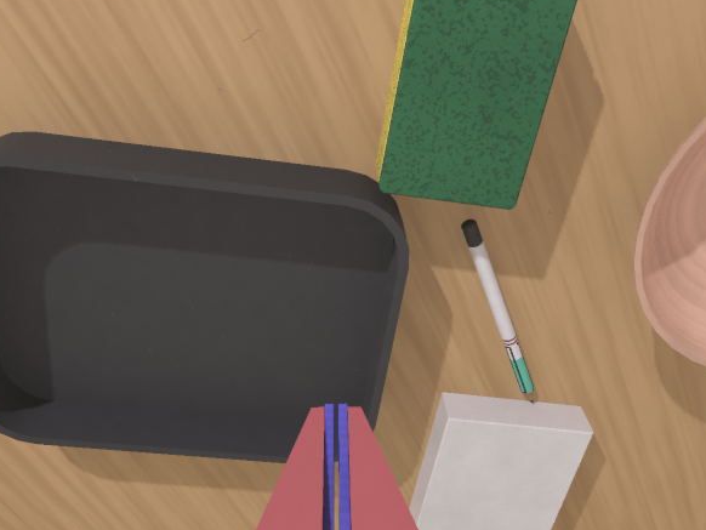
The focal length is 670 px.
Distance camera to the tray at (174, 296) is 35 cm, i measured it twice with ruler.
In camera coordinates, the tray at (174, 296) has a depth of 35 cm.
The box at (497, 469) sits 39 cm from the camera.
